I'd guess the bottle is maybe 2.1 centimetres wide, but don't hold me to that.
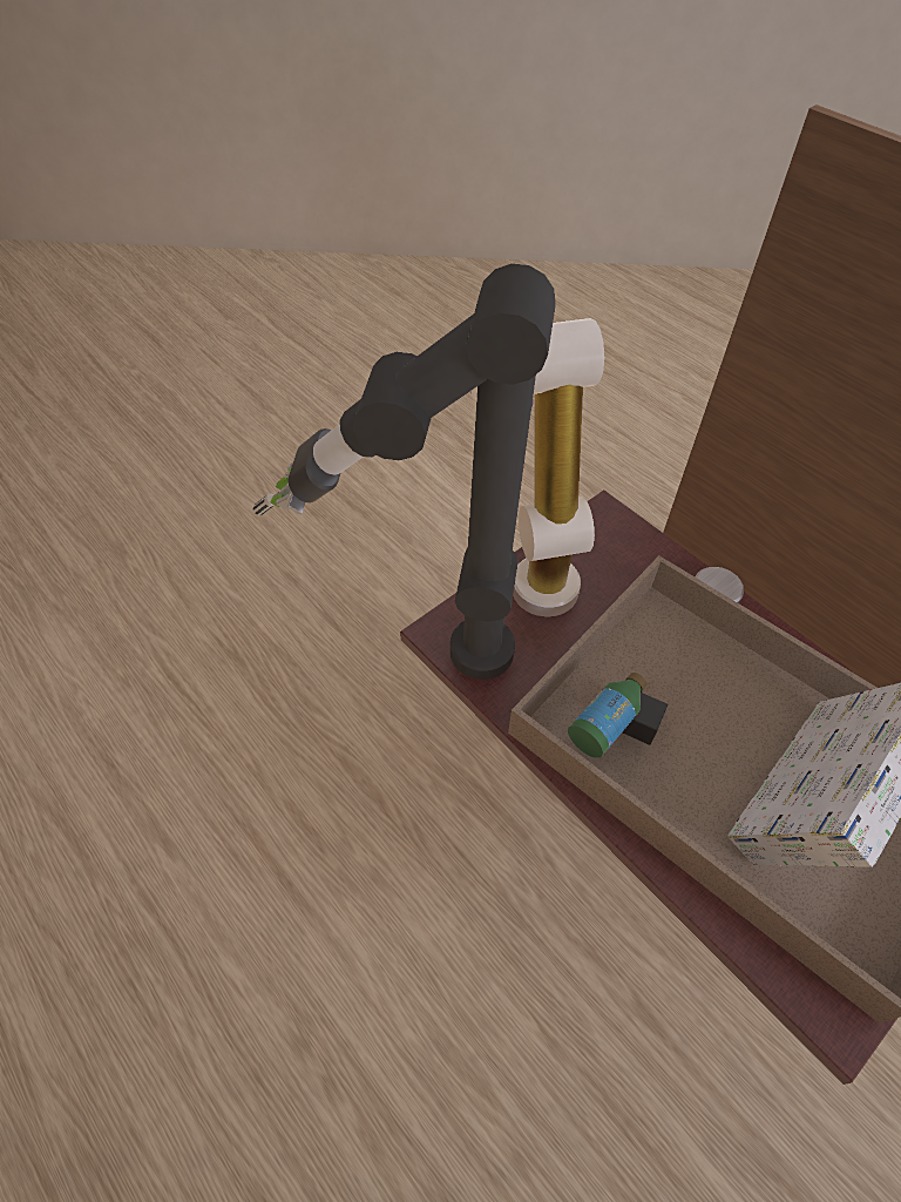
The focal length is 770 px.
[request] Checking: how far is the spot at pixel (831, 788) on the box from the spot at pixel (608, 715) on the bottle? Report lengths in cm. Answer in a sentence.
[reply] They're about 29.5 centimetres apart.
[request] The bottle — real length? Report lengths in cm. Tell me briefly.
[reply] Looks like 14.4 centimetres.
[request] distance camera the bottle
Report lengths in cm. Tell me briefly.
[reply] Around 109.1 centimetres.
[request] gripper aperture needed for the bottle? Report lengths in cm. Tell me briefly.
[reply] Maybe 5.9 centimetres.
